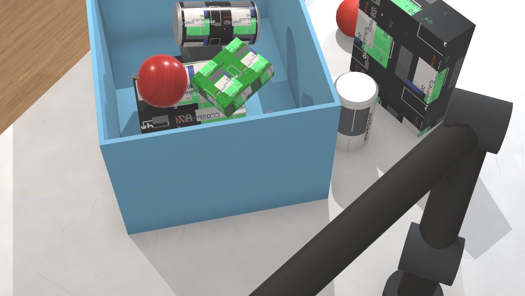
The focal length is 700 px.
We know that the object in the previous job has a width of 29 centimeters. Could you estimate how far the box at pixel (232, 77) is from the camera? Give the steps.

True size ≈ 9.7 cm
Opposite edges: (207, 100), (257, 53)
Apparent size = √((257 - 207)² + (100 - 53)²) = 69 px
Depth = focal length × true size / apparent size = 700 × 9.7 / 69 = 98.4 cm
